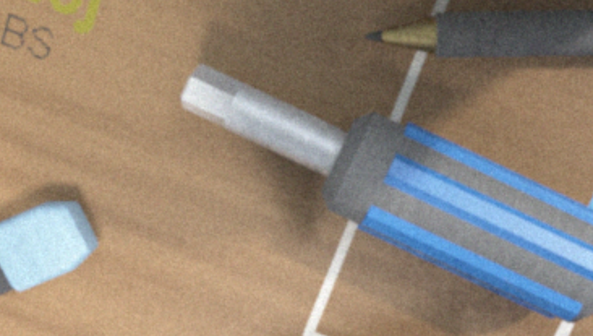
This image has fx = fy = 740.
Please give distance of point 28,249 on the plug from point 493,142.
0.106 m.
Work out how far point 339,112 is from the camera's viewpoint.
0.163 m.
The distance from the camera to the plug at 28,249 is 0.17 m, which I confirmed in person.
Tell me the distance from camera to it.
0.17 m.
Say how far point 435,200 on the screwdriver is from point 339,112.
0.034 m.
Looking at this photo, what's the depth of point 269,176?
0.167 m.
